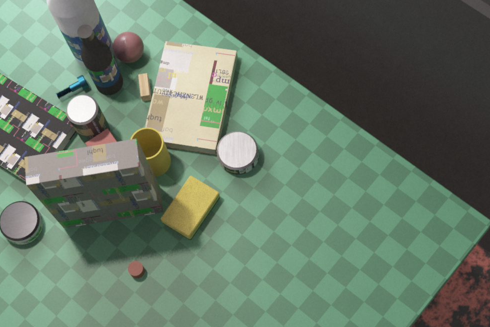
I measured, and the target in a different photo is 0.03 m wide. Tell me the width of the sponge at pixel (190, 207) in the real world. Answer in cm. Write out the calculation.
Depth ≈ 193.4 cm
Edges: (175, 197), (206, 218)
Span in the image = √((206 - 175)² + (218 - 197)²) = 37 px
Focal length ≈ 970 px
True span = depth · span in the image / focal length = 193.4 · 37 / 970 = 7.4 cm
